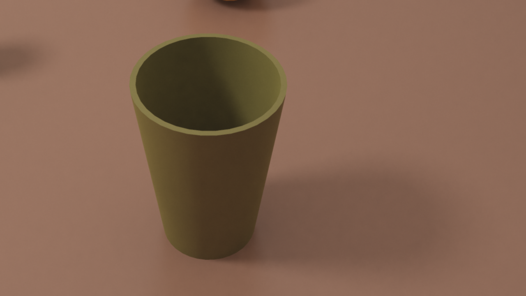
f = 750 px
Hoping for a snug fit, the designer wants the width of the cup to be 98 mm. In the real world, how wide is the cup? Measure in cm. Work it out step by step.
Depth ≈ 37.2 cm
Edges: (147, 160), (277, 128)
Span in pixels = √((277 − 147)² + (160 − 128)²) = 134 px
True span = depth × span in pixels ÷ focal length = 37.2 × 134 ÷ 750 = 6.6 cm
